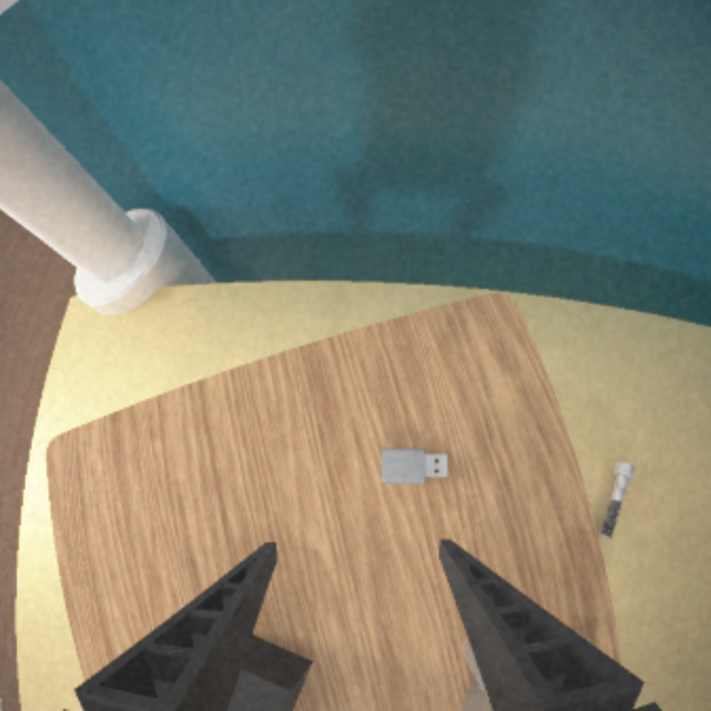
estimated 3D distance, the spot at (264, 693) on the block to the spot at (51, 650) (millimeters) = 202
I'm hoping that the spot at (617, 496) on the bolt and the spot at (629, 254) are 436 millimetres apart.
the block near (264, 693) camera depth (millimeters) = 141
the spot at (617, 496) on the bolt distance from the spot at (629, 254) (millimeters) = 215
